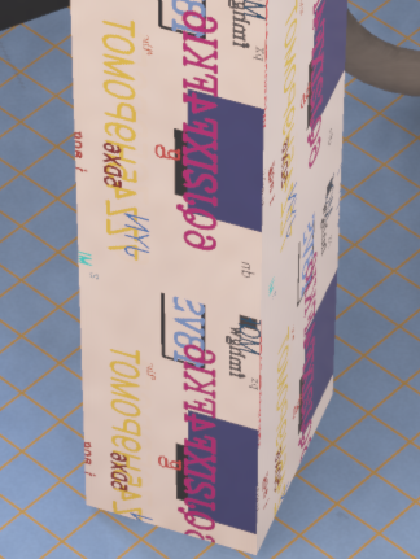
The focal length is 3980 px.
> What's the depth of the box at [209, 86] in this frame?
70.1 centimetres
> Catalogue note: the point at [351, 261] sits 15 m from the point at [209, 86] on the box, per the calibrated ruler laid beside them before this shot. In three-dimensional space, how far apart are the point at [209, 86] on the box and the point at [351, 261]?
Roughly 15.2 centimetres. The 15 m figure must have the wrong number or unit.
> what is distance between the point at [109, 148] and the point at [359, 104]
16.6 centimetres
